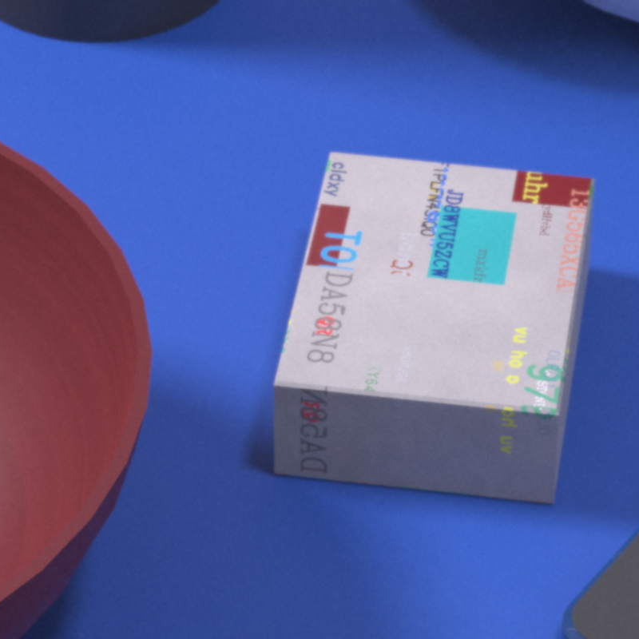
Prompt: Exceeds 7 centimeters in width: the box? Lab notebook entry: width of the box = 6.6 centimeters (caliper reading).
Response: Nope.

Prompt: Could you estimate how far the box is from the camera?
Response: 81.2 centimeters.

